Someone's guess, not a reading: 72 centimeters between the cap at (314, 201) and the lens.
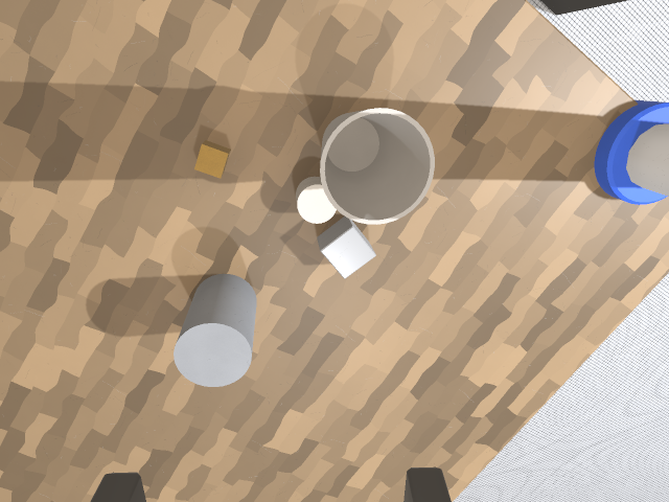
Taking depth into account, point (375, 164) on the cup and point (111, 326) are 28 centimeters apart.
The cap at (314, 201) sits 36 centimeters from the camera.
